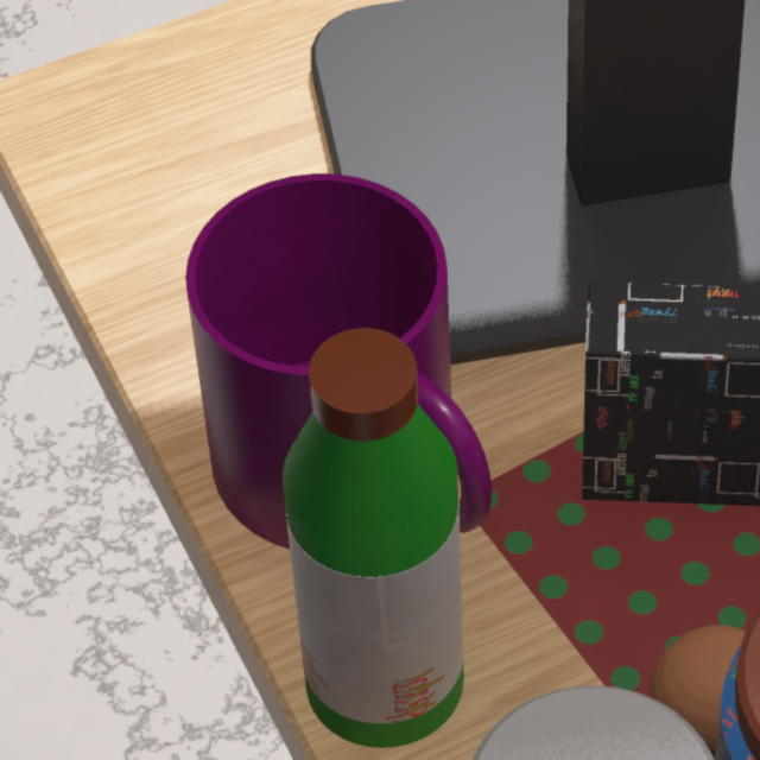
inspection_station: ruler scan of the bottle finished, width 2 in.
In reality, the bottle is 2 in wide.
